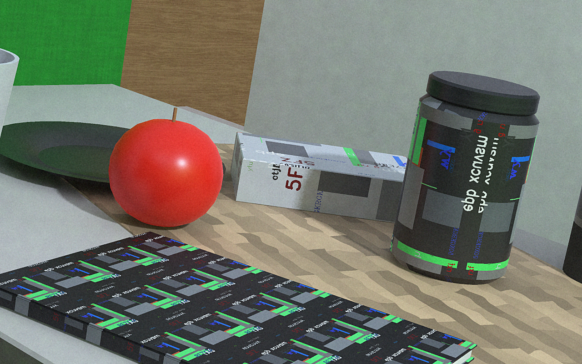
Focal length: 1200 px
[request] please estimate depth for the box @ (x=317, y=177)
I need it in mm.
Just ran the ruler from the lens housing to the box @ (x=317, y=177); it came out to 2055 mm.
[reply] 2055 mm.
